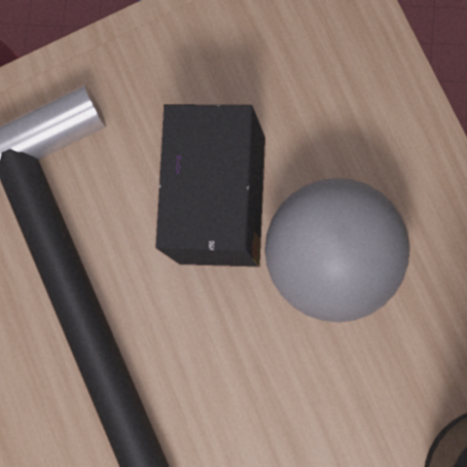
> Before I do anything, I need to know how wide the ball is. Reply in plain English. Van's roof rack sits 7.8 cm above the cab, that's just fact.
My estimate is 7.2 cm.
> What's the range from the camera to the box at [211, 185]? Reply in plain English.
Around 49.8 cm.
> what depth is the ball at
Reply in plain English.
It's 47.7 cm away.
